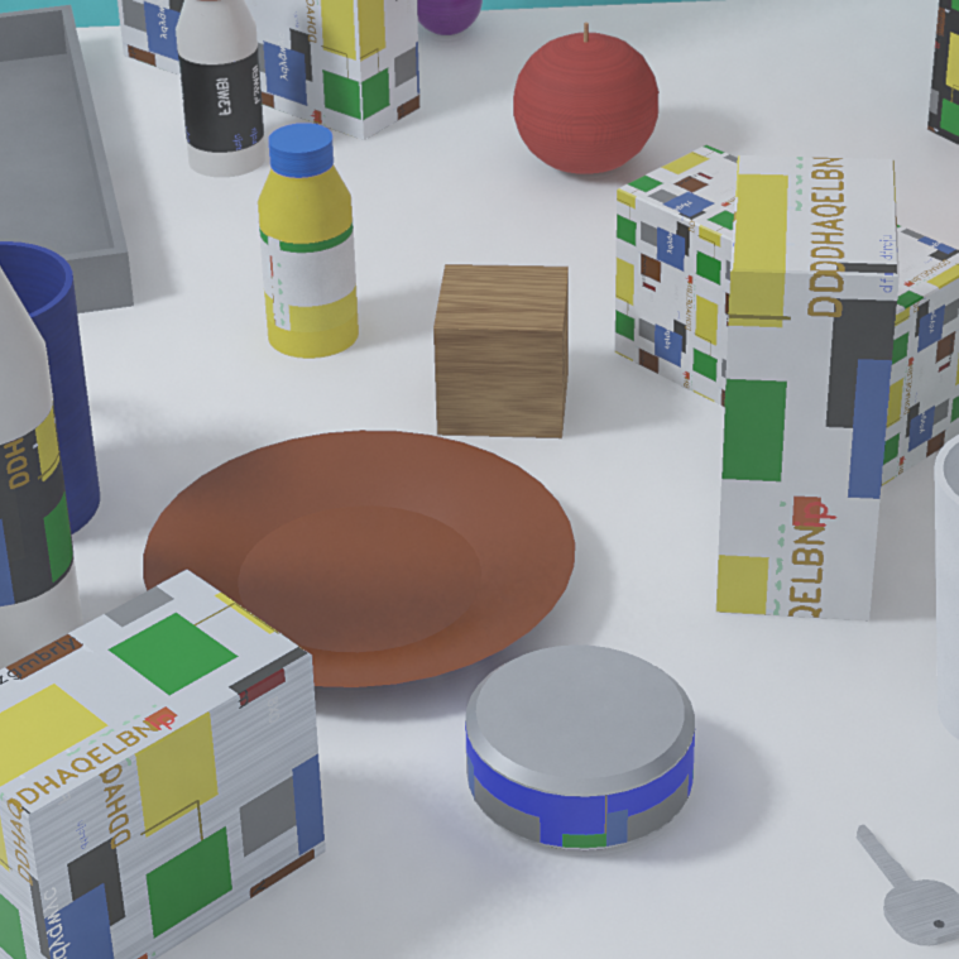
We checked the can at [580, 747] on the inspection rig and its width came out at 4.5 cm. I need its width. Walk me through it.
Actual size = 4.5 cm (from the question)
No estimate is needed, so the answer is 4.5 cm.
